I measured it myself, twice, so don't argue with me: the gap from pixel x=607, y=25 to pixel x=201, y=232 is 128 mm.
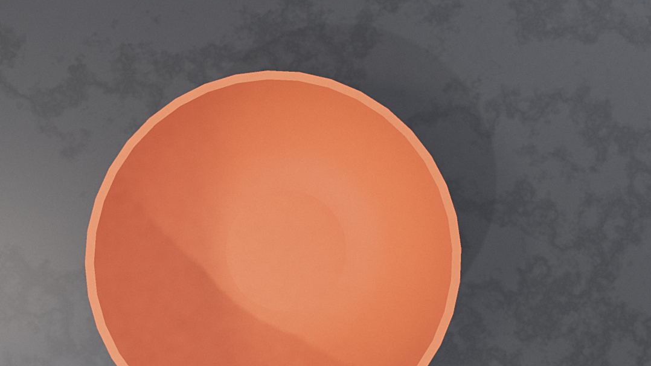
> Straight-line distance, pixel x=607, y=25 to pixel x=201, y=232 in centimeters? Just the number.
12.8
